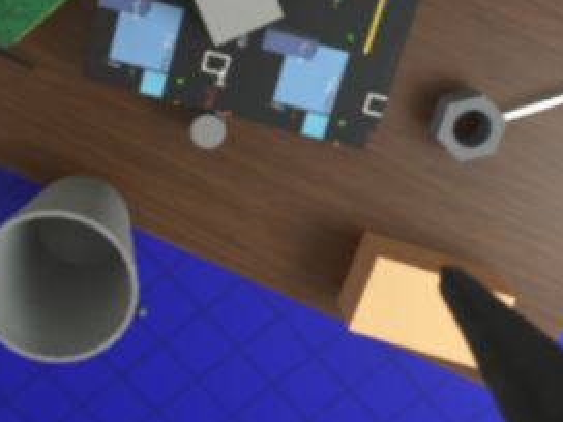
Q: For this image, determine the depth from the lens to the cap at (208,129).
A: 50.7 cm.
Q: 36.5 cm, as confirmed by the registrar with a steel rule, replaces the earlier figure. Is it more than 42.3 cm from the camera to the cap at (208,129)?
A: No.
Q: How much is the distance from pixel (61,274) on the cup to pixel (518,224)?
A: 21.9 cm.
